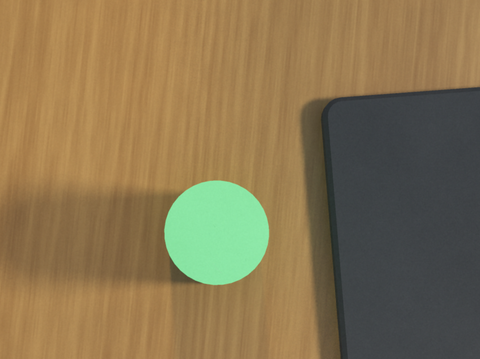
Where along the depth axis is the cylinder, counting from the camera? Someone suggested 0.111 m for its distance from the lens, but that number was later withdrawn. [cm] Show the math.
True span ≈ 4.0 cm
Endpoints: (164, 232), (268, 232)
Span in the image = 268 - 164 = 104 px
Focal length ≈ 1220 px
Depth = focal length * true span / span in the image = 1220 * 4.0 / 104 = 46.9 cm
